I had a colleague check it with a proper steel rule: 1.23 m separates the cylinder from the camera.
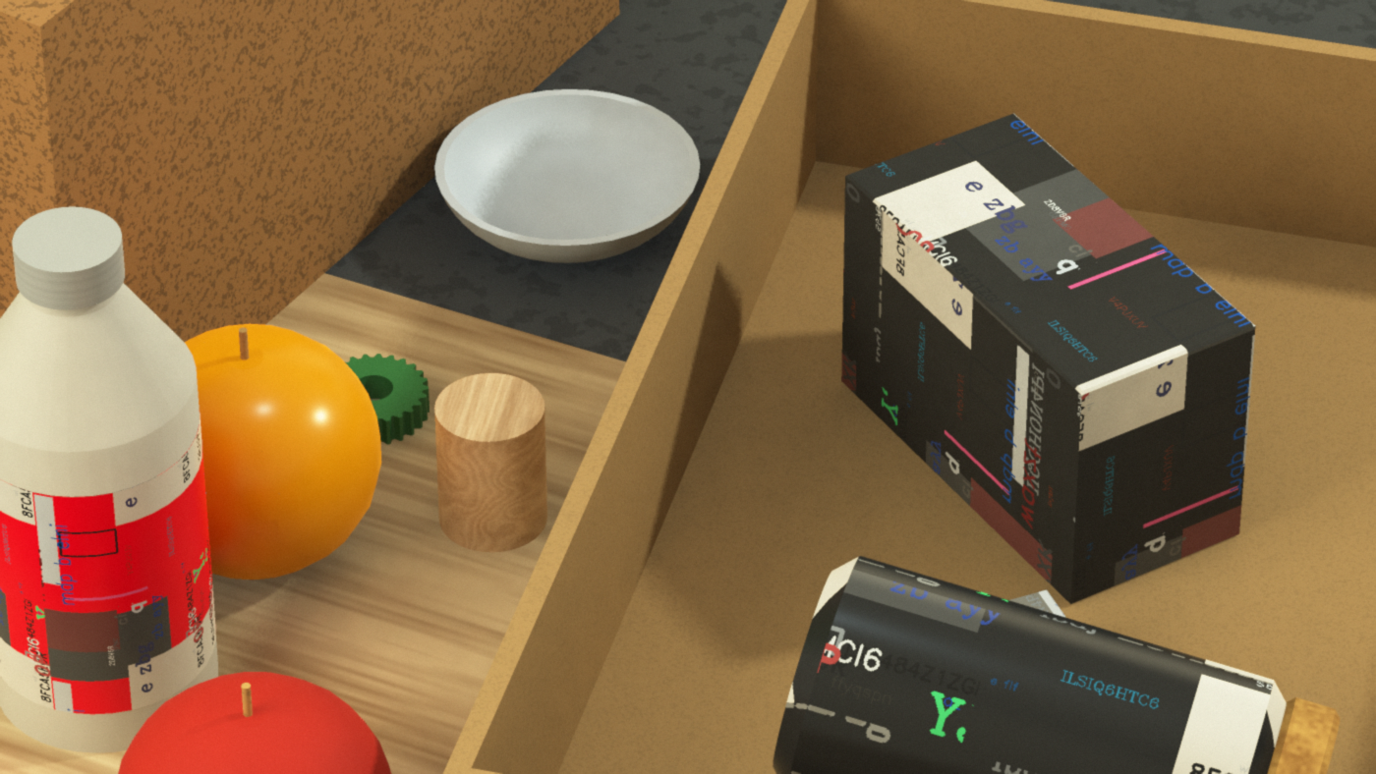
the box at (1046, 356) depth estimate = 1.2 m
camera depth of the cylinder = 1.23 m
